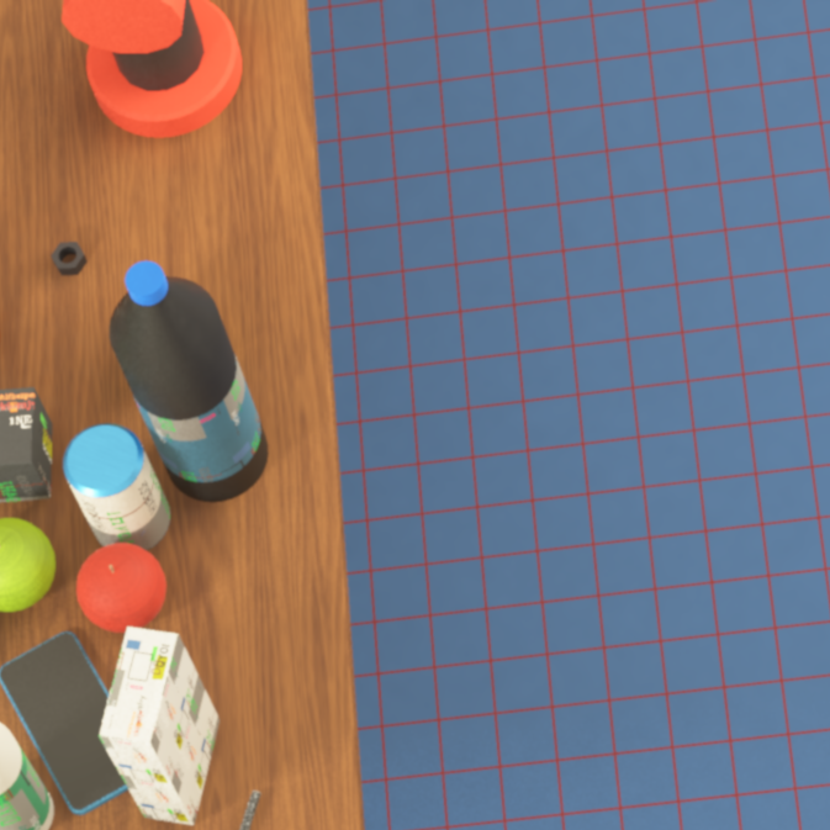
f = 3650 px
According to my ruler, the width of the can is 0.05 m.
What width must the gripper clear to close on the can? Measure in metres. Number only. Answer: 0.05
